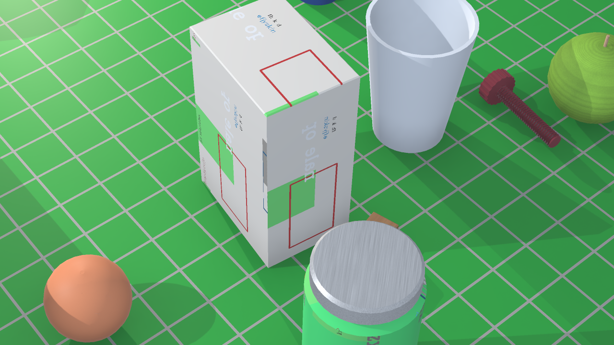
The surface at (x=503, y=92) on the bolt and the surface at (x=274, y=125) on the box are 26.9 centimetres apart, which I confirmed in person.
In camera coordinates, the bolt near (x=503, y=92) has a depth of 84 centimetres.
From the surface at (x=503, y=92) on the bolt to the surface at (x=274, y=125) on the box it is 26.9 centimetres.
